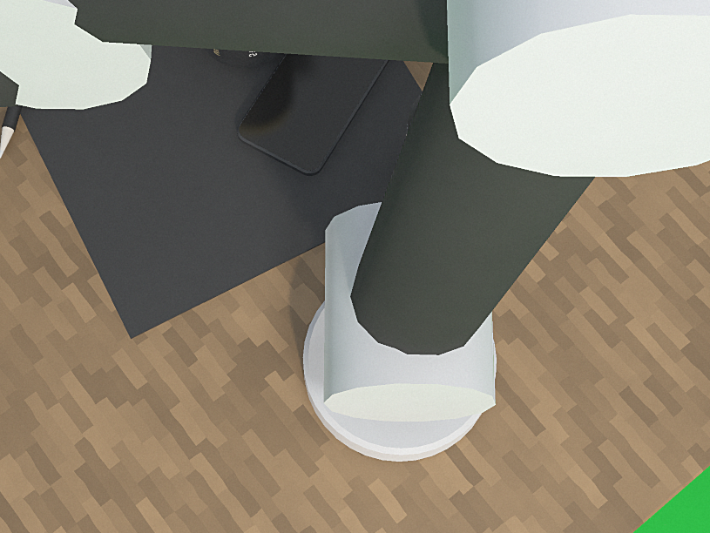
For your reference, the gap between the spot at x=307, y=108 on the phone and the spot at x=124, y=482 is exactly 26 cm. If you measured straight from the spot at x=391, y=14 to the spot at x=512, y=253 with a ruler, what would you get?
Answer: 13.3 cm
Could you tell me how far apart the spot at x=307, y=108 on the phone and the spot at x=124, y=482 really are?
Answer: 26 cm
